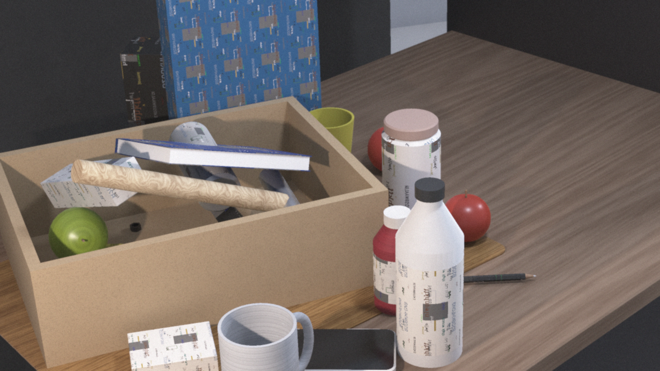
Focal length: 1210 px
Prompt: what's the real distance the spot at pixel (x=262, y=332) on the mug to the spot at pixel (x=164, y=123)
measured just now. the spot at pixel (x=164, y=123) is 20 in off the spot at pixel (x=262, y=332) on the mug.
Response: From what you told me, 20 in.

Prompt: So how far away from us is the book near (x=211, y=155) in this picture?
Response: It's 62.4 in away.

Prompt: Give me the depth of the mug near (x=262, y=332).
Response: 55.2 in.

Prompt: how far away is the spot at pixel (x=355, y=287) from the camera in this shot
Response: That's 64.4 in.

